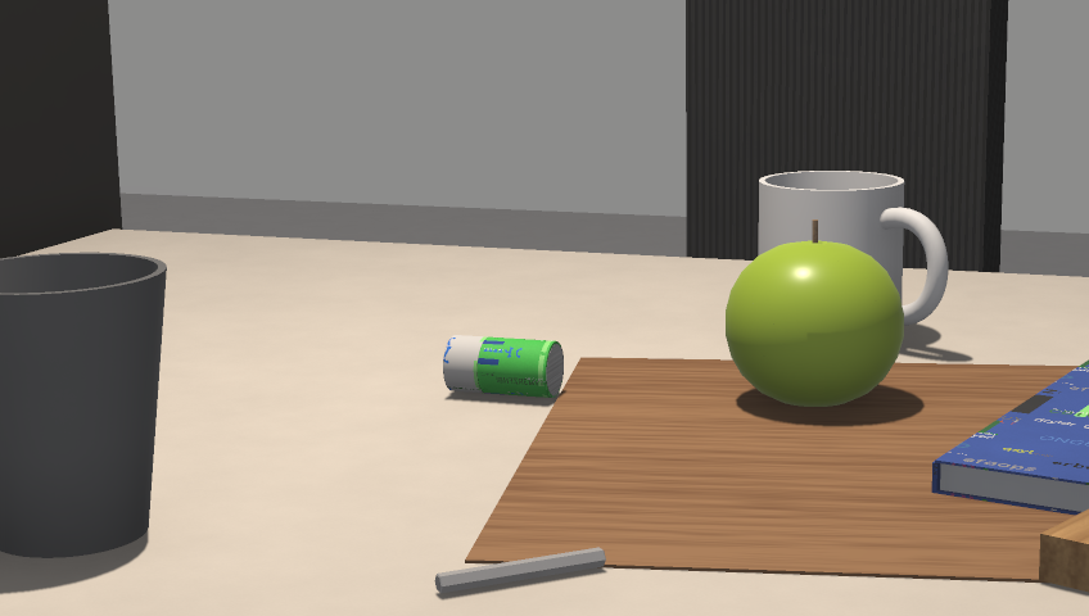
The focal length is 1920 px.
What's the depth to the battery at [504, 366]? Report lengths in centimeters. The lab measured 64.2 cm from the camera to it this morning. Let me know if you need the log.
The depth is 64.2 cm.
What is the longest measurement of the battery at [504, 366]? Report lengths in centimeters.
4 cm end to end.
